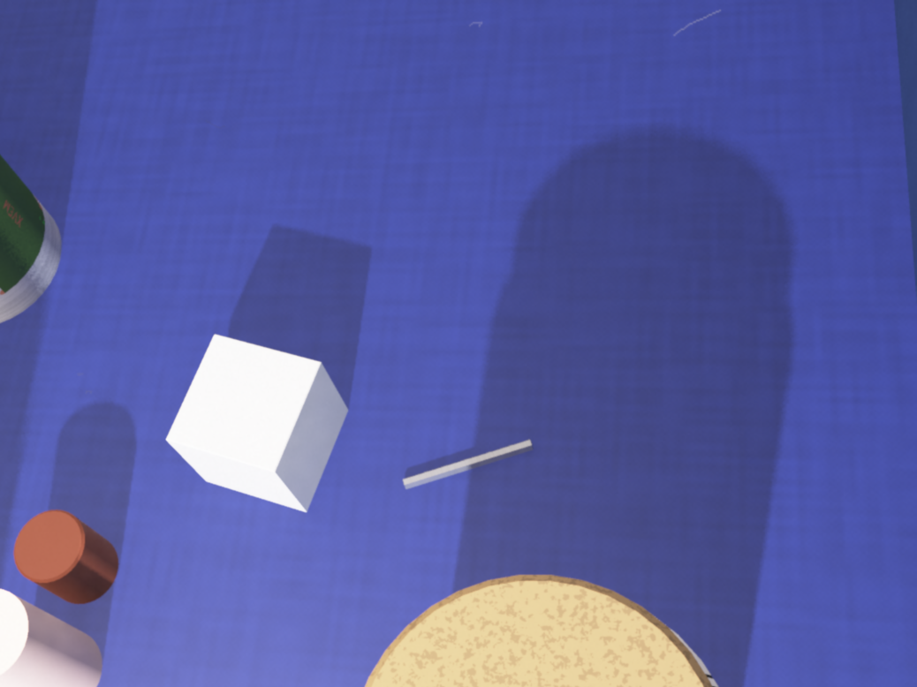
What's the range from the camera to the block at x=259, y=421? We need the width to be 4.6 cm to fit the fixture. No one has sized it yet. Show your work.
Actual size ≈ 5.5 cm
Edge pixels: (188, 391), (332, 449)
Size in pixels = √((332 − 188)² + (449 − 391)²) = 155 px
Focal length ≈ 1180 px
Distance from the camera = focal length × actual size ÷ size in pixels = 1180 × 5.5 ÷ 155 = 41.9 cm
